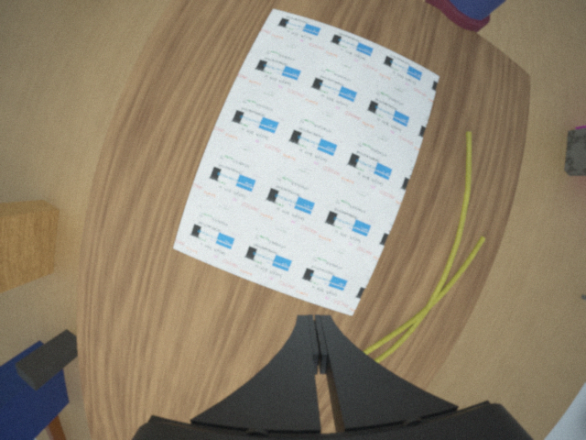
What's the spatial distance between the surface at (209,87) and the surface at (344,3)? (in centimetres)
19.2

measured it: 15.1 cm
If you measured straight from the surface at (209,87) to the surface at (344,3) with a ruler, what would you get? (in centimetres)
15.1

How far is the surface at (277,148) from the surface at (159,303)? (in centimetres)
17.4

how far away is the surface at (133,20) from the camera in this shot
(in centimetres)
82.6

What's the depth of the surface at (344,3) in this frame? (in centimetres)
18.7

